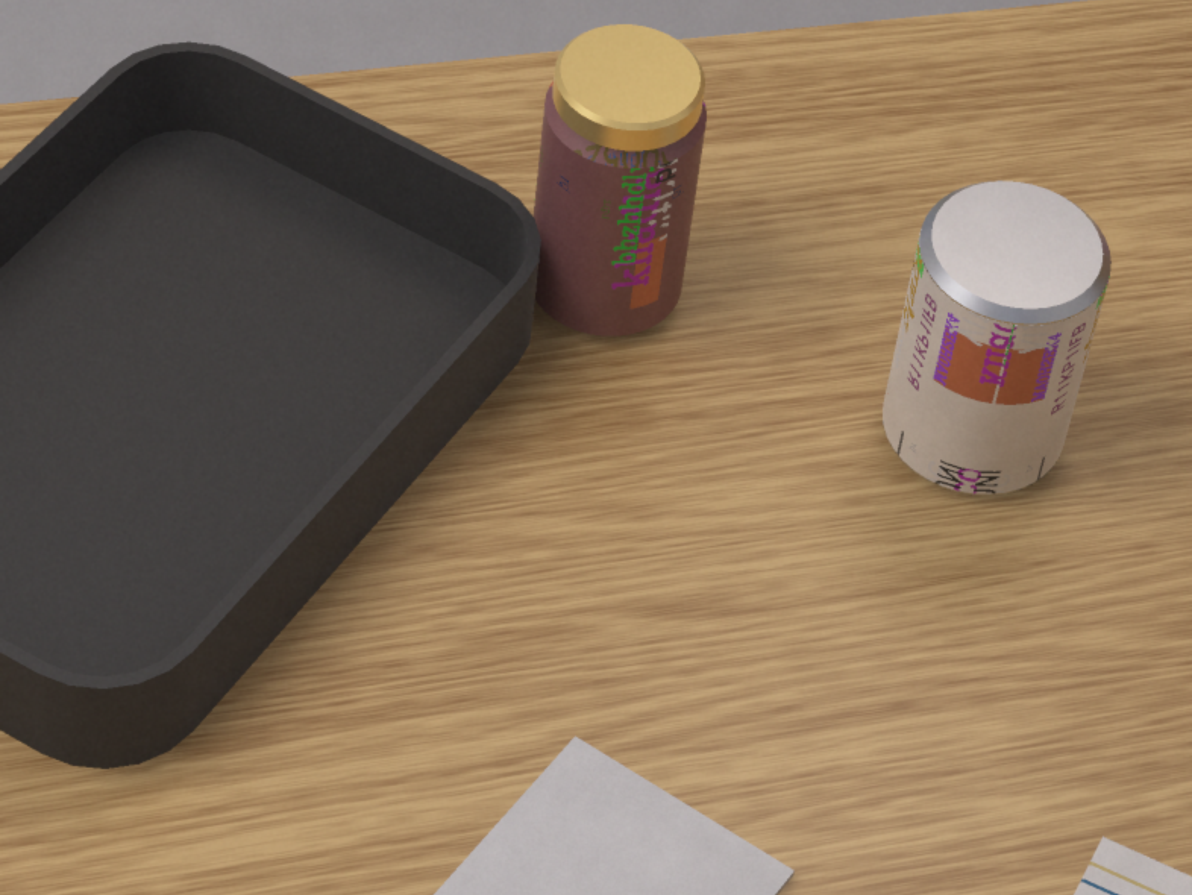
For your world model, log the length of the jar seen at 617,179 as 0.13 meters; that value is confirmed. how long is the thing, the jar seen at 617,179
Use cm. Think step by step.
Physical size ≈ 13.0 cm (your figure)
There's nothing to calculate: the length is 13.0 cm.
